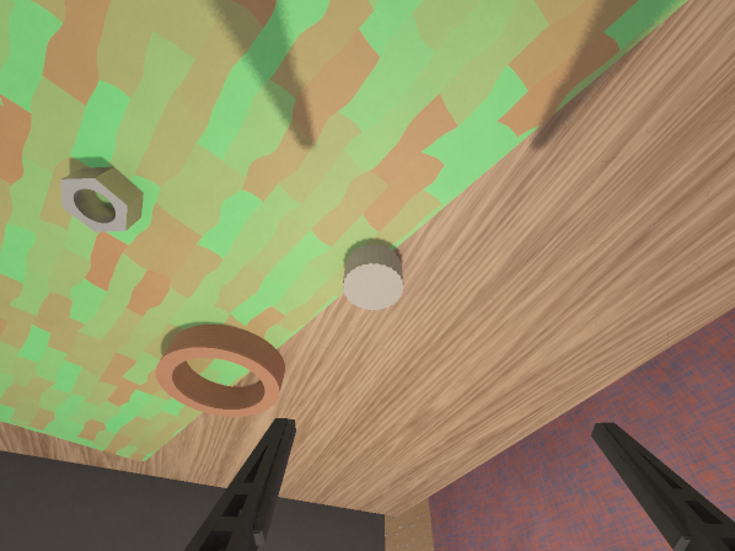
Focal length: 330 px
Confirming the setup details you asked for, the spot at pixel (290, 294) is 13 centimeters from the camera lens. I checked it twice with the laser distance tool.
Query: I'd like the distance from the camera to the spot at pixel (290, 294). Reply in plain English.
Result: 13 centimeters from the camera.
